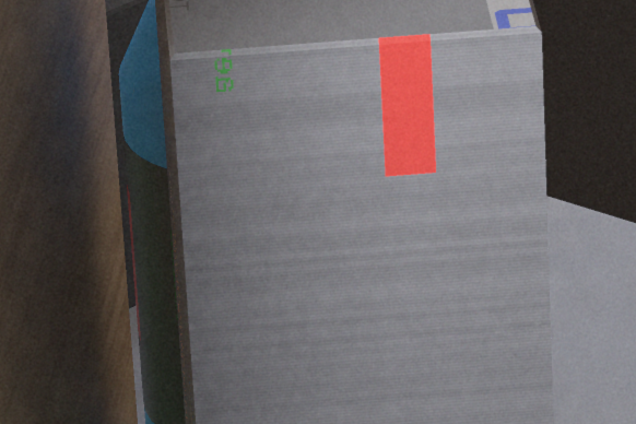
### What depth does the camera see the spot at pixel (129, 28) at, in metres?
Approx. 1.061 m

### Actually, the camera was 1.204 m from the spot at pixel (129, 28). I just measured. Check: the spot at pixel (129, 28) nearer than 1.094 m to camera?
No

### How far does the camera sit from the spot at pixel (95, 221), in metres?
Approx. 1.037 m

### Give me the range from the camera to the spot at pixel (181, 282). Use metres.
Approx. 0.91 m

